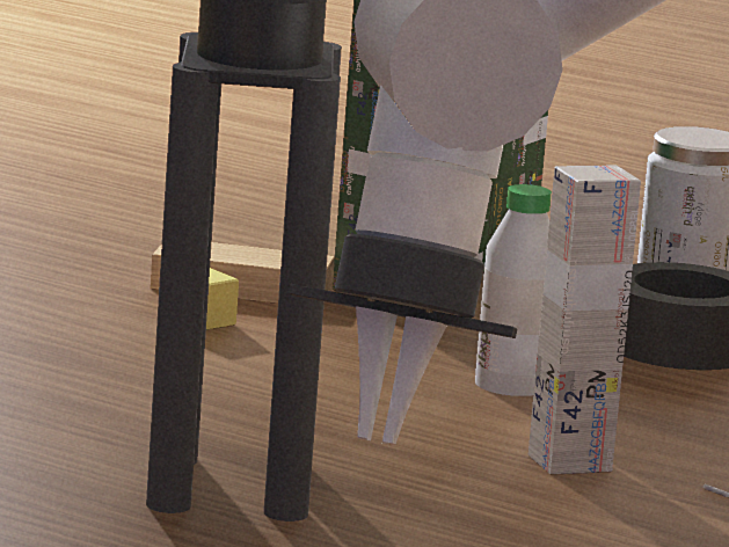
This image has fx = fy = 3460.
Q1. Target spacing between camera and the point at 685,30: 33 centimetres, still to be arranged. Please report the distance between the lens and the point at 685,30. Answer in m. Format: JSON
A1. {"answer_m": 3.67}

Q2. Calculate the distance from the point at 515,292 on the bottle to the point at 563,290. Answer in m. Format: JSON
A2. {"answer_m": 0.17}

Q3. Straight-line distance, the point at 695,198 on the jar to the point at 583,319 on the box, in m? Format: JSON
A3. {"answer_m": 0.45}

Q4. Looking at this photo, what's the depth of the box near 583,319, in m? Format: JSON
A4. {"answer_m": 2.21}

